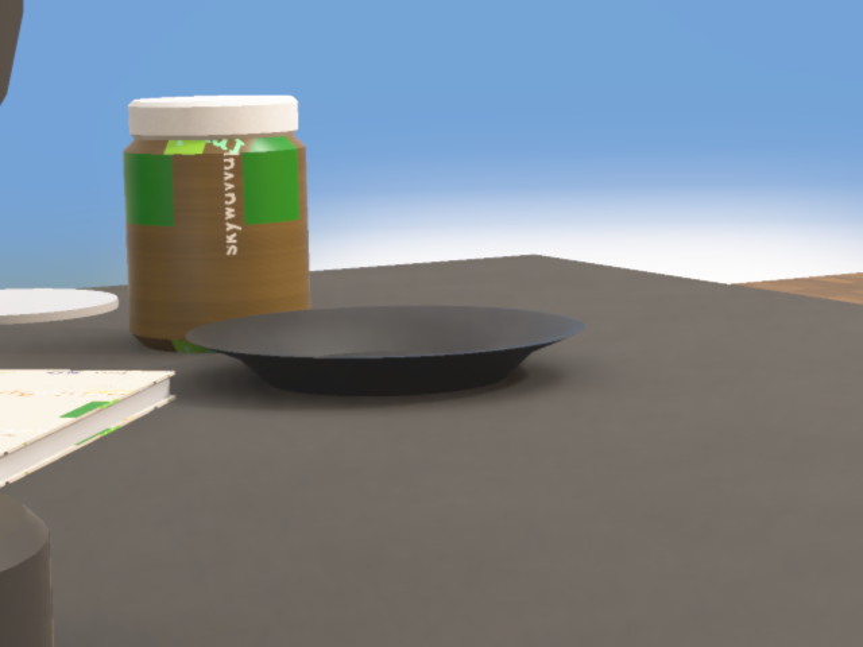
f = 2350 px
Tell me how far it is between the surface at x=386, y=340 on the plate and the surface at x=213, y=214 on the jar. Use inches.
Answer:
The distance from the surface at x=386, y=340 on the plate to the surface at x=213, y=214 on the jar is 3.3 inches.
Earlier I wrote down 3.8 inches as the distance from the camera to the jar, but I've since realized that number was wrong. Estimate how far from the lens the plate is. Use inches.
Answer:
The range from the camera to the plate is 35 inches.
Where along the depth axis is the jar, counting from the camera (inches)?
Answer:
The jar is at a depth of 35.6 inches.
